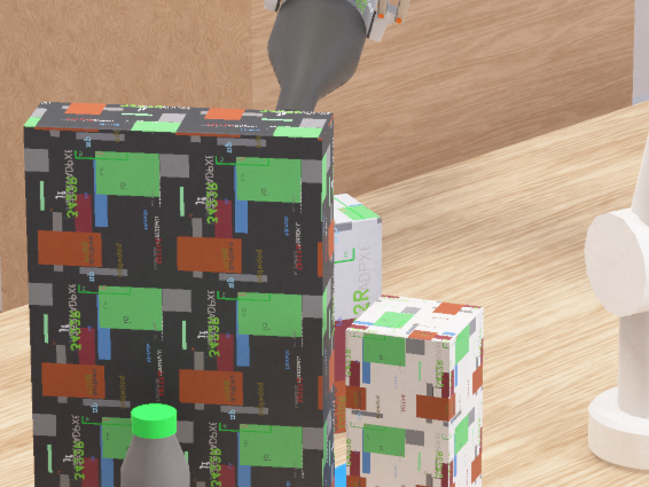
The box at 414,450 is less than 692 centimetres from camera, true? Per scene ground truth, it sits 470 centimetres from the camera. yes
